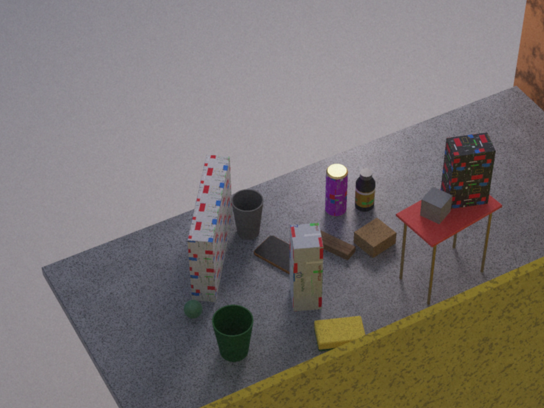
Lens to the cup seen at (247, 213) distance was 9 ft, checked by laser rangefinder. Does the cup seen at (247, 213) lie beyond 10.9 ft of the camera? No.
